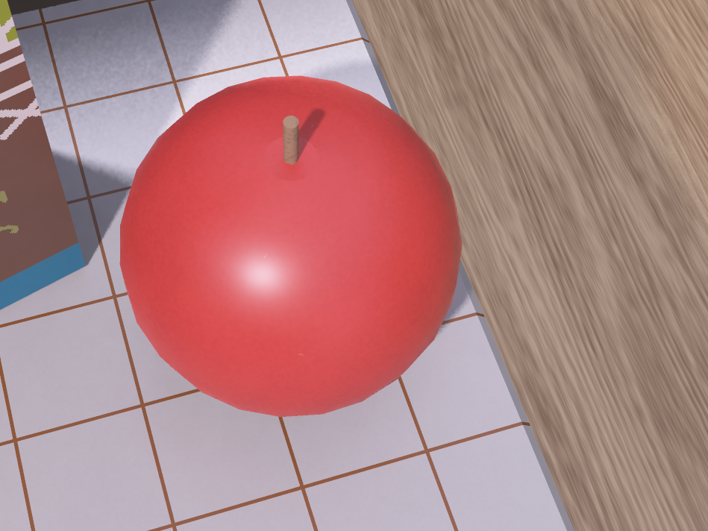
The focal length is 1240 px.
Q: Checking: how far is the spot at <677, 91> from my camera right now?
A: Around 138.9 centimetres.
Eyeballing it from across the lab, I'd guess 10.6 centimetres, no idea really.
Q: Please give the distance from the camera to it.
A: Roughly 138.9 centimetres from the viewpoint.
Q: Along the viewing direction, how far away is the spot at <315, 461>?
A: 24 centimetres, roughly.
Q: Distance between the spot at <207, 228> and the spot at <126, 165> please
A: 7.6 centimetres
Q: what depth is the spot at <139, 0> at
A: Somewhere near 29.5 centimetres.
